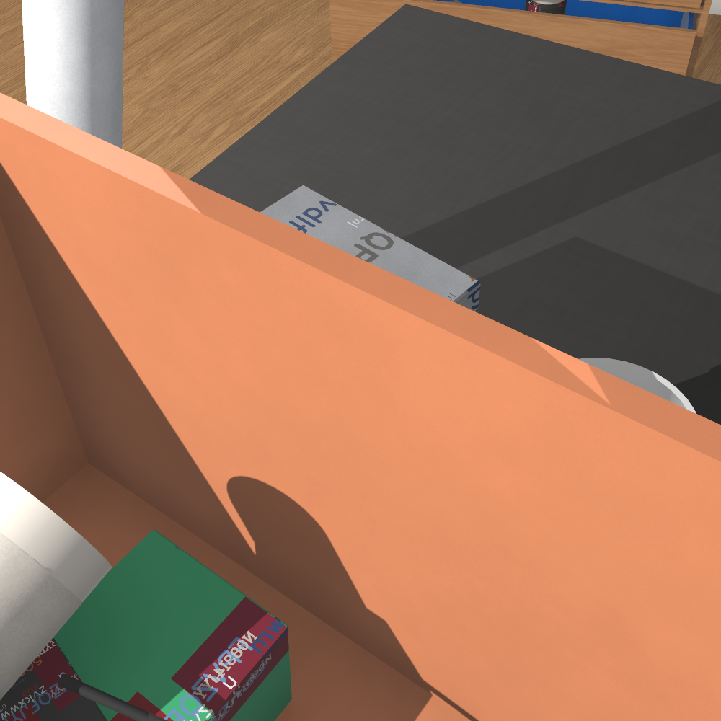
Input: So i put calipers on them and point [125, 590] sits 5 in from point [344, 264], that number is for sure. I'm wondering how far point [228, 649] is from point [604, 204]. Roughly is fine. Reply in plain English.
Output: Measured point to point, point [604, 204] and point [228, 649] are 13 in apart.
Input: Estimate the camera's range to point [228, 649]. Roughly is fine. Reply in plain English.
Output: Seen from the camera, point [228, 649] lies at a depth of 10 in.
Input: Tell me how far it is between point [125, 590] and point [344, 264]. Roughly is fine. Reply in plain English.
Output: Going straight from point [125, 590] to point [344, 264] covers 5 in.
